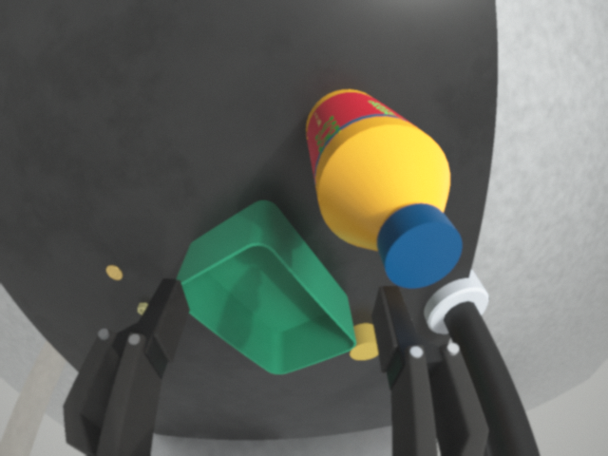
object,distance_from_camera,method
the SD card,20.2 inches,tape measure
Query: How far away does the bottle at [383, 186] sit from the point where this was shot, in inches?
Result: Its depth is about 4.5 inches.
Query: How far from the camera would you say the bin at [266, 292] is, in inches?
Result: The bin at [266, 292] sits about 13.1 inches away.
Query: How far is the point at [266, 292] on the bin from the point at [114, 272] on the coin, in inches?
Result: roughly 7.3 inches
